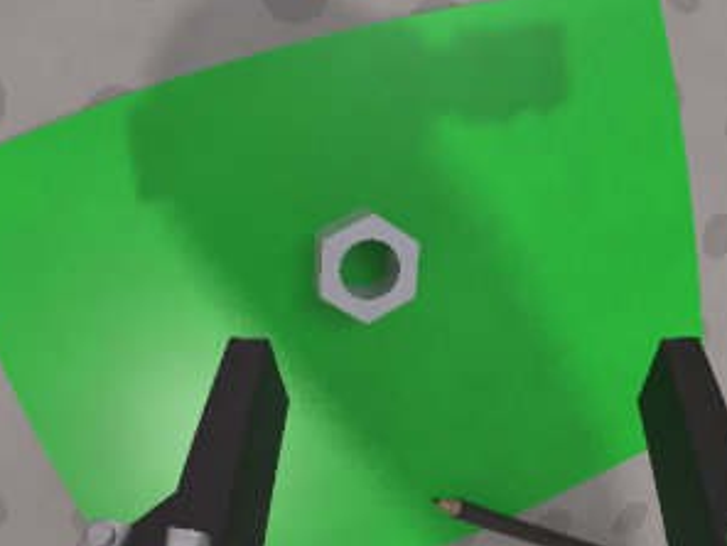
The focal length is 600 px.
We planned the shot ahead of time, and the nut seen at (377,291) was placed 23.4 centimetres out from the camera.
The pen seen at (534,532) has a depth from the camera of 28.6 centimetres.
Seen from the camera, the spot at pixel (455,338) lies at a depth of 25.9 centimetres.
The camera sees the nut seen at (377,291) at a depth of 23.4 centimetres.
